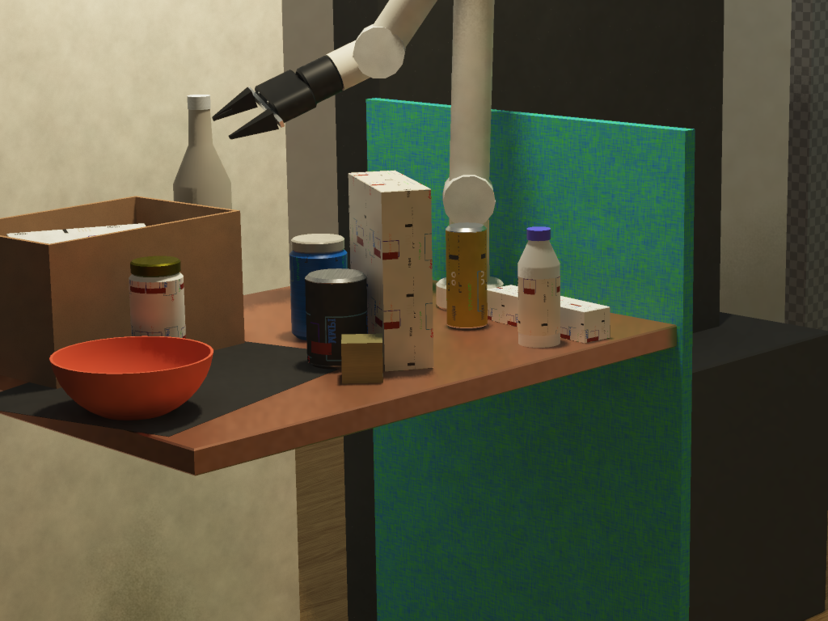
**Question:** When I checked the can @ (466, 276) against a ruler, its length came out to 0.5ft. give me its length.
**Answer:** 0.5ft.

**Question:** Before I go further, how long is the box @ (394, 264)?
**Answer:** 0.9ft.

